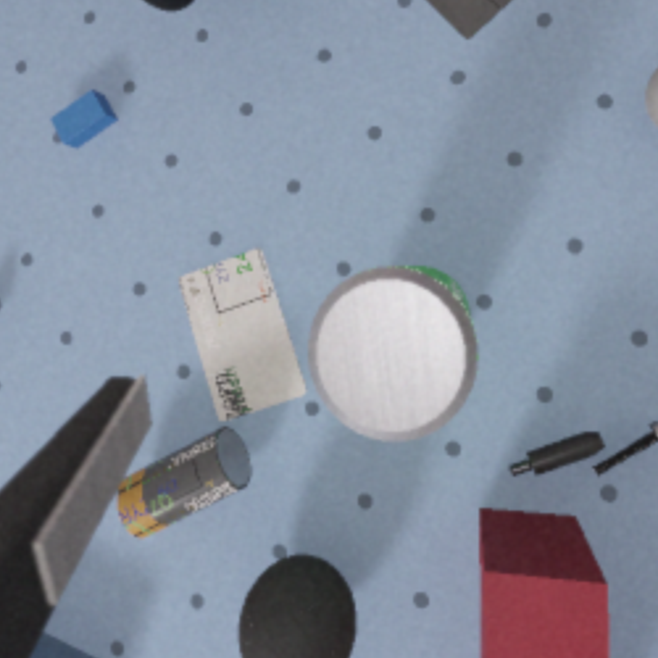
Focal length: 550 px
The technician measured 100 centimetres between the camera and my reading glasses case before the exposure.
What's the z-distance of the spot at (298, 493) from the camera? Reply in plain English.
Depth: 32.6 centimetres.

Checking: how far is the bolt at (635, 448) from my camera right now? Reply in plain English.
That's 27.4 centimetres.

